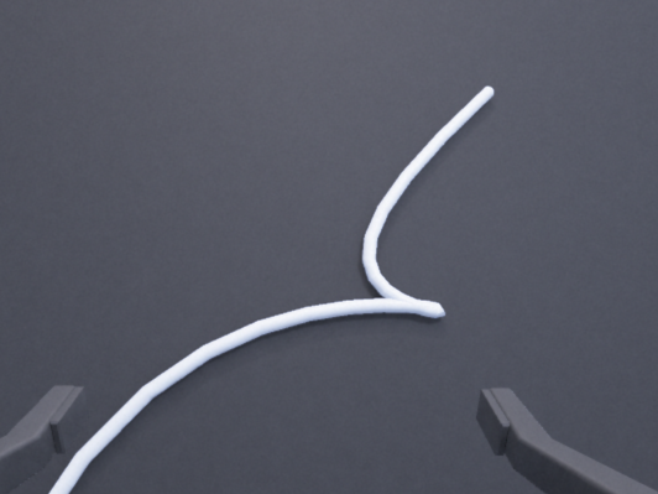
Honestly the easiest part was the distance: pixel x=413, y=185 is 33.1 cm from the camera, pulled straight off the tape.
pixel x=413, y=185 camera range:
33.1 cm
